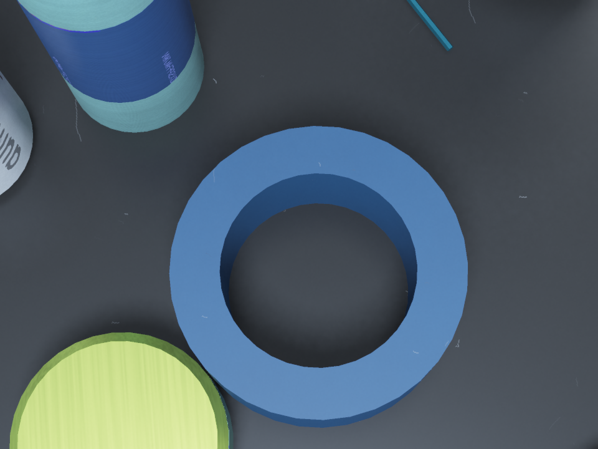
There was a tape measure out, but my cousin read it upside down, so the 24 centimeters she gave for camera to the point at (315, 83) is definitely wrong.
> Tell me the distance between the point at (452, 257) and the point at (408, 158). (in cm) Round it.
Somewhere around 4 centimeters.
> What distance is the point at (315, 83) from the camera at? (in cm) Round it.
The point at (315, 83) sits about 53 centimeters away.
